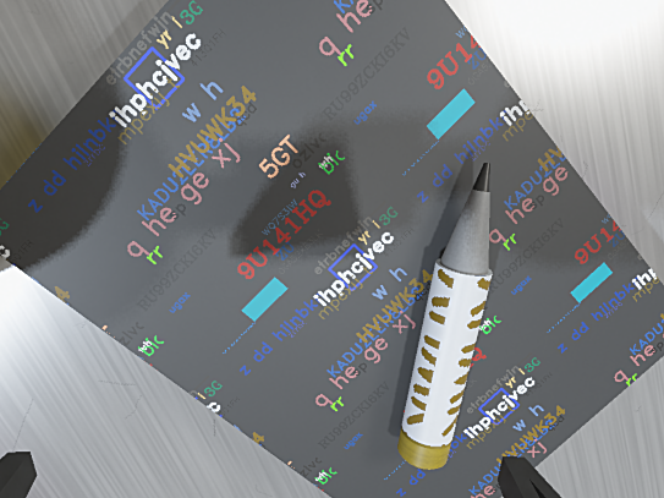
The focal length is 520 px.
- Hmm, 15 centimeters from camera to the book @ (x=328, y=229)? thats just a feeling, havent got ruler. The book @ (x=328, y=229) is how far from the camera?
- 13.6 centimeters
